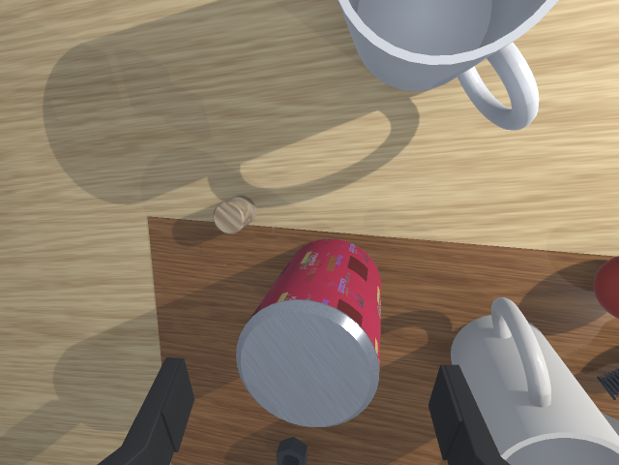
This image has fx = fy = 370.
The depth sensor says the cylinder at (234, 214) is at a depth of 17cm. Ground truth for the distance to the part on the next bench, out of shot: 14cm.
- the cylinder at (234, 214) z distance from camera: 17cm.
